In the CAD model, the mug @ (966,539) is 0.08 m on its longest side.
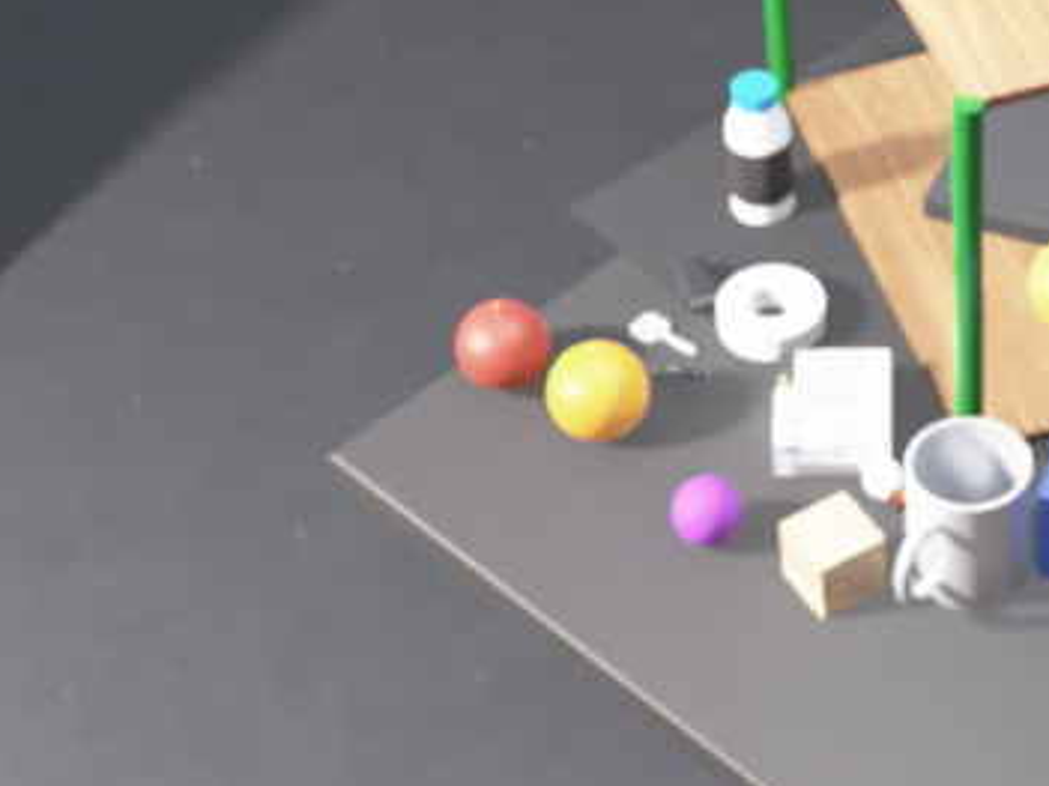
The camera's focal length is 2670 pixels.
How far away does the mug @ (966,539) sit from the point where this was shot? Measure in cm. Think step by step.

Real size ≈ 8.0 cm, as given
Opposite edges: (963, 419), (963, 608)
Size in the image = 608 - 419 = 189 px
Depth = focal length × real size / size in the image = 2670 × 8.0 / 189 = 113.0 cm
